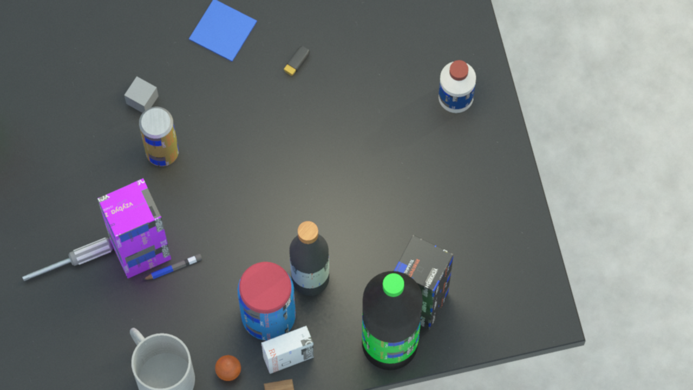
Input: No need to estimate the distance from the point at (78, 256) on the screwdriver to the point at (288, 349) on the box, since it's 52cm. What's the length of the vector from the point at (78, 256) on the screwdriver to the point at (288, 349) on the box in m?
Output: 0.52 m
